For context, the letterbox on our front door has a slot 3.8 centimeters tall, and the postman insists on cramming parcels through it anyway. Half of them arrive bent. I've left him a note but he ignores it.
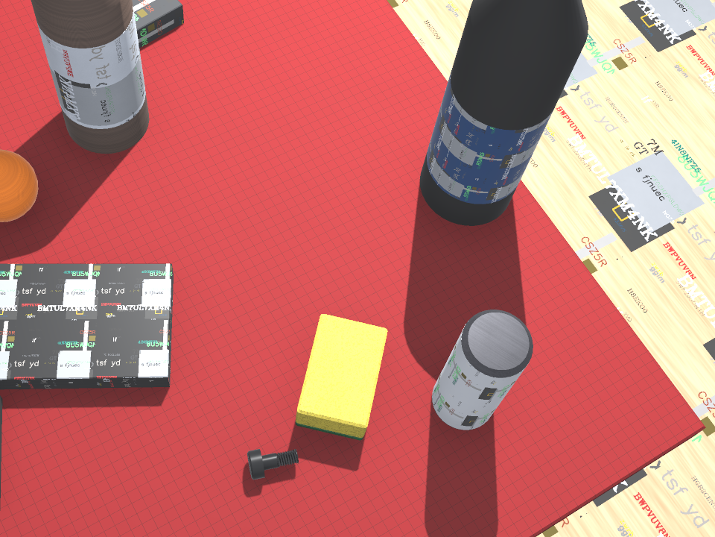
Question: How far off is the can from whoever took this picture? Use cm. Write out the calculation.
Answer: Real size ≈ 5.0 cm
Edges: (450, 354), (511, 386)
Apparent size = sqrt((511 - 450)^2 + (386 - 354)^2) = 69 px
Focal length ≈ 990 px
Depth = focal length * real size / apparent size = 990 * 5.0 / 69 = 71.7 cm
